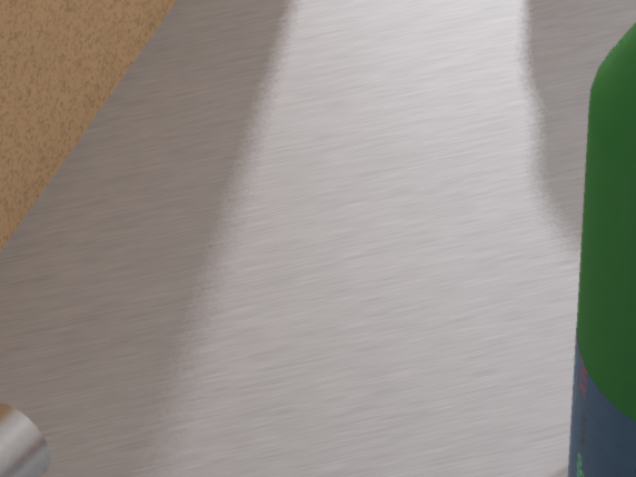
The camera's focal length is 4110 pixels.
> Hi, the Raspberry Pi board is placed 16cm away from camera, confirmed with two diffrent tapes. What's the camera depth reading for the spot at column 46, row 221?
About 132.4cm.
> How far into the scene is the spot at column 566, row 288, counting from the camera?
About 130cm.
